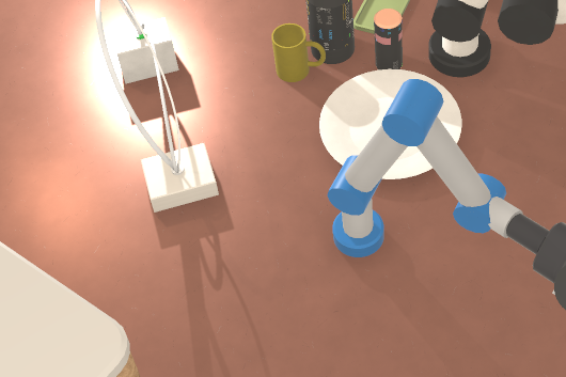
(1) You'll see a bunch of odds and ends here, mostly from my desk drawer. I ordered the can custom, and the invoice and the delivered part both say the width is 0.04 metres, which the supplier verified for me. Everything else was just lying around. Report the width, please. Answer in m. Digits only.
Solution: 0.04
